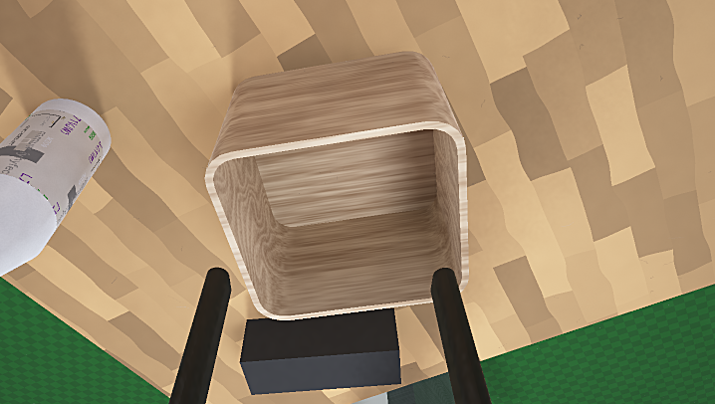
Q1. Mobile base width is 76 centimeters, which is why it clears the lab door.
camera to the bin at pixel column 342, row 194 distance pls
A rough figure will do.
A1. 36 centimeters

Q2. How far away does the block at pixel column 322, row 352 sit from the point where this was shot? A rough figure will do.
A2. 41 centimeters

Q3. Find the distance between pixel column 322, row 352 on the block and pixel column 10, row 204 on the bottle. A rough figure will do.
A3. 25 centimeters

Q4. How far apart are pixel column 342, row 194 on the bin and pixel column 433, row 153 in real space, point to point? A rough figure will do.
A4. 7 centimeters

